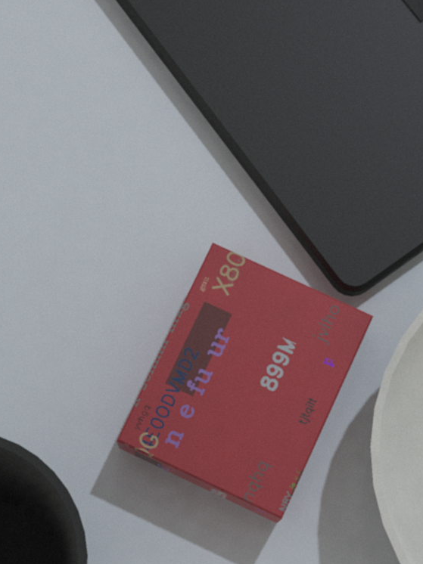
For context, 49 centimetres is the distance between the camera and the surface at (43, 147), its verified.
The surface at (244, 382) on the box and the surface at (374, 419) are 4.3 centimetres apart.
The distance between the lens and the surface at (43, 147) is 49 centimetres.
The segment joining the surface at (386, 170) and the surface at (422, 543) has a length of 12.4 centimetres.
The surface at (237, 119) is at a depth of 48.4 centimetres.
